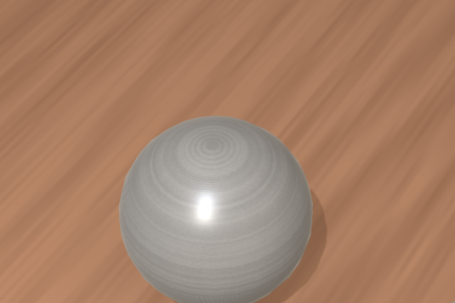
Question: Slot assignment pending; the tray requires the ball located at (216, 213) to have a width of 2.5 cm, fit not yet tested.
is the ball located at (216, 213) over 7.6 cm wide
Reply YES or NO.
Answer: NO

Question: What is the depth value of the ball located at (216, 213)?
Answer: 33.6 cm

